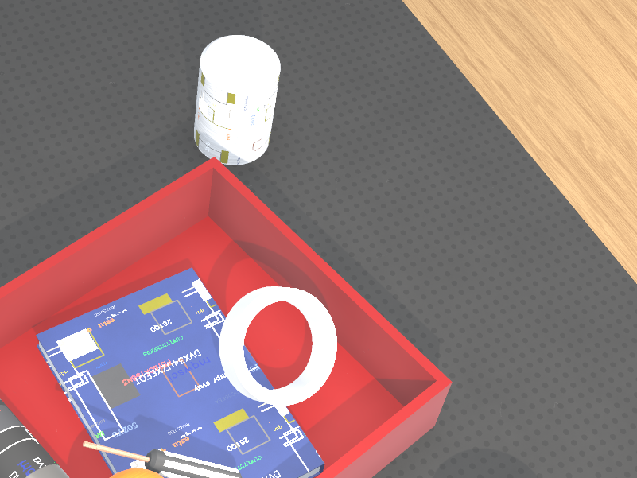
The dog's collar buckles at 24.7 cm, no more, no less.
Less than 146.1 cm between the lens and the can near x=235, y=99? yes
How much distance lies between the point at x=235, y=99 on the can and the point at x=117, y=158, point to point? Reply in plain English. 14.4 cm
